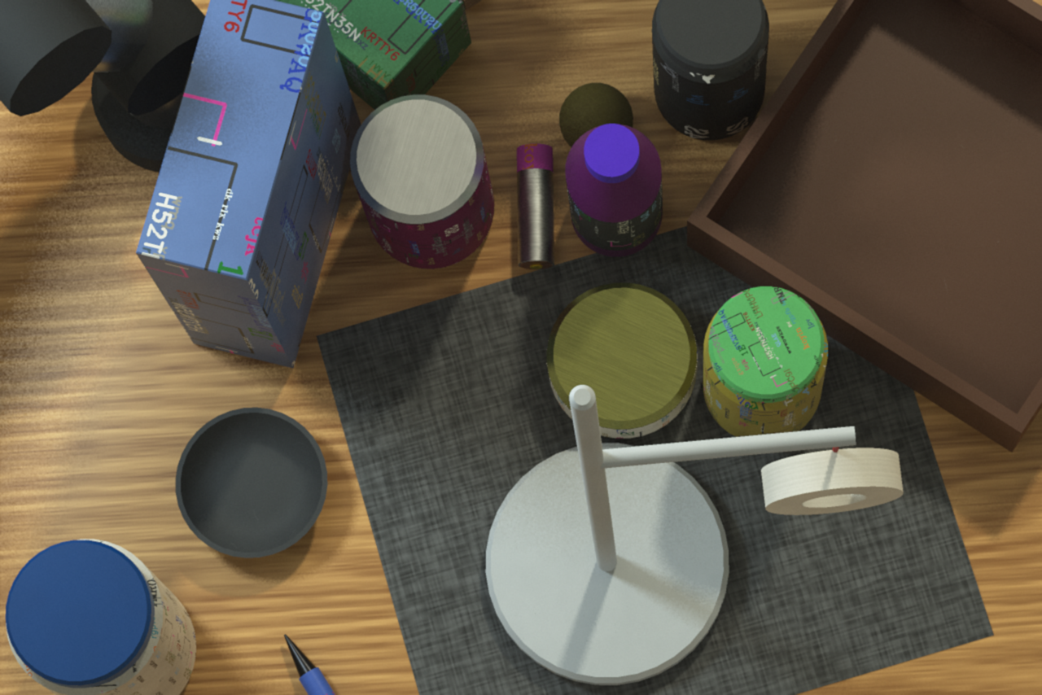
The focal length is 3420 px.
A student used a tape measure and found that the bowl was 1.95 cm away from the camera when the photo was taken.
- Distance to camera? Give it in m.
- About 1.95 metres, going by the photo. Is 1.95 cm a typo?
